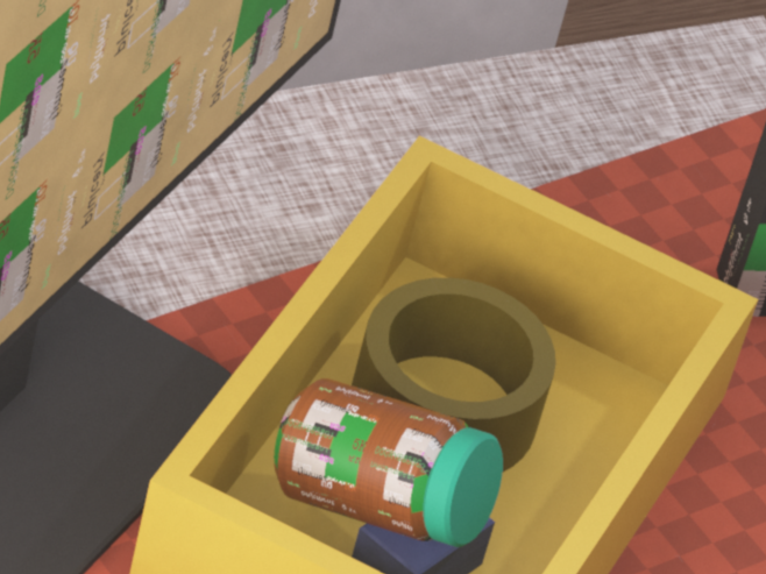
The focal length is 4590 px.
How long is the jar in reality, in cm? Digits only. 11
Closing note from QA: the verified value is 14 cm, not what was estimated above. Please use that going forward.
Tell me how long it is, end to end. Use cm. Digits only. 14
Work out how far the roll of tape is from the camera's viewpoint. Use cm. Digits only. 300
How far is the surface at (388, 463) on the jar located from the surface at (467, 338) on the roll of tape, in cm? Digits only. 22
